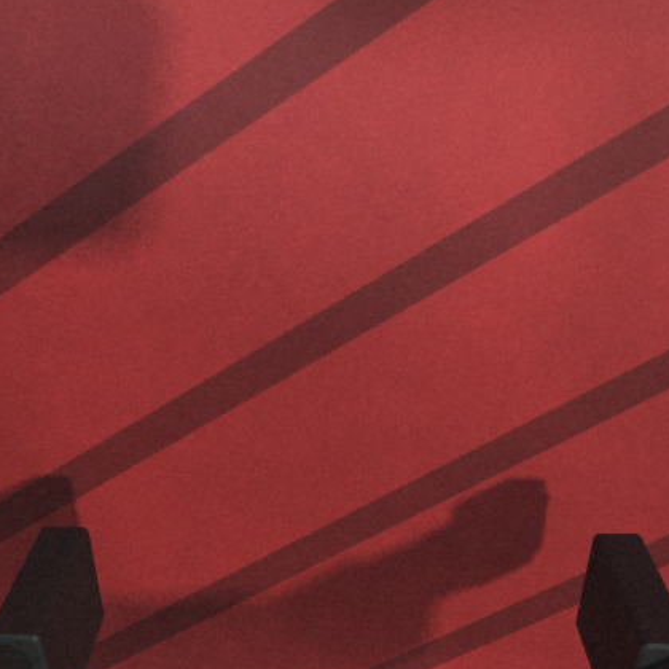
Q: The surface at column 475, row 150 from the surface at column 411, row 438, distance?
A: around 56 mm
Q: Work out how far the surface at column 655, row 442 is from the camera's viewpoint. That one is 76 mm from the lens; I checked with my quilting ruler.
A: 76 mm
